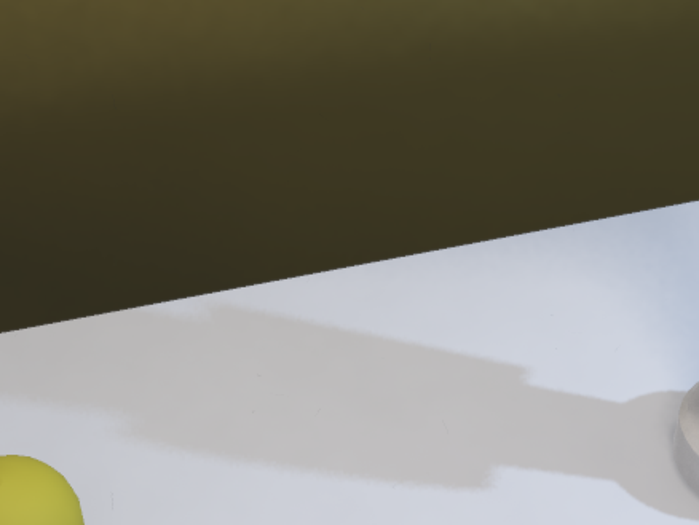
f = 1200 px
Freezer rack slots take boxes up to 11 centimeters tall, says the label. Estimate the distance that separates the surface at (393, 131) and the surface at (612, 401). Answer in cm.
41.1 centimeters
